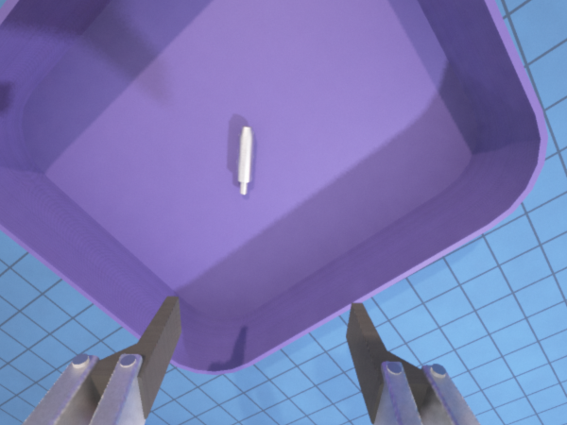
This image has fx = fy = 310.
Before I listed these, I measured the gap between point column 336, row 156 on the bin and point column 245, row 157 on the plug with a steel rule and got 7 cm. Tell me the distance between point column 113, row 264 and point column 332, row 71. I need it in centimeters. 22 cm.
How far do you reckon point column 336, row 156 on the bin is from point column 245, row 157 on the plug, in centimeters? 7 cm.
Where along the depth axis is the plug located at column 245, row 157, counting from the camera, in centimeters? 23 cm.
